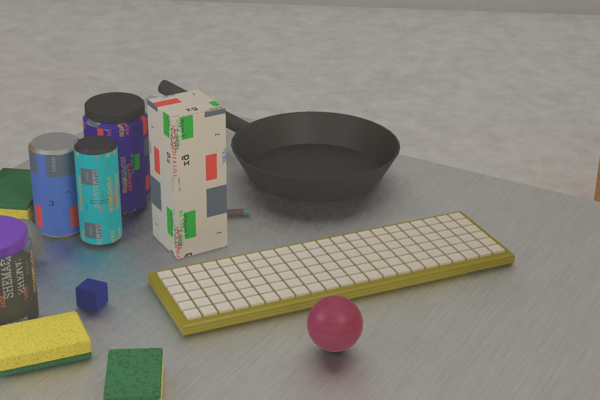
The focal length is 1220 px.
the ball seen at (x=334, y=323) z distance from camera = 4.3 feet.
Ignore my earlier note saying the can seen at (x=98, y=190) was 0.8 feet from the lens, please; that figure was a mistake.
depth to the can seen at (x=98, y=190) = 4.9 feet.
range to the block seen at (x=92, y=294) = 4.6 feet.
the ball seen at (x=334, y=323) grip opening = 0.2 feet.
